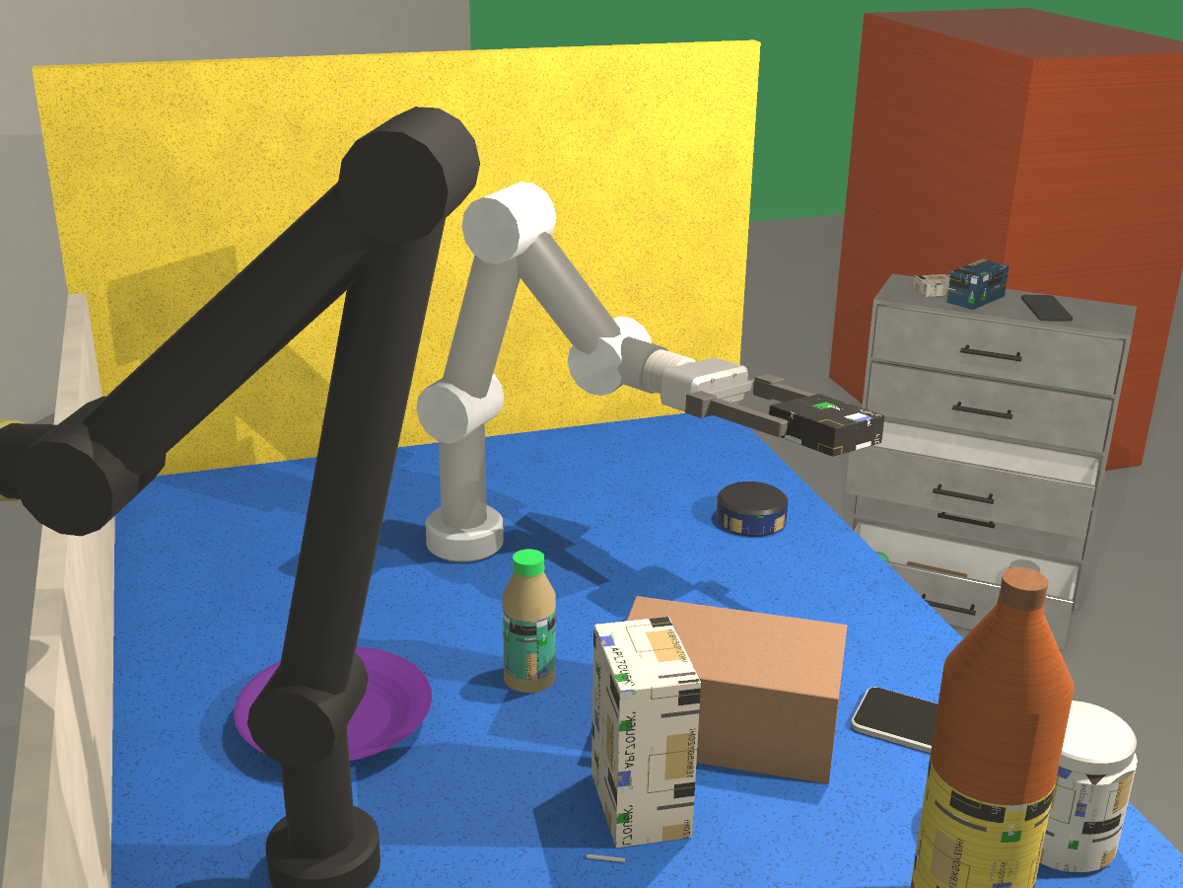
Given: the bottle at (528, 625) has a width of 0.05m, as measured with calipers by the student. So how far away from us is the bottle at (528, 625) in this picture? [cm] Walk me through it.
Real span = 5.0 cm (as stated)
Endpoints: (503, 621), (554, 621)
Span in pixels = 554 − 503 = 51 px
Focal length ≈ 1330 px
Depth = focal length × real span ÷ span in pixels = 1330 × 5.0 ÷ 51 = 130.4 cm
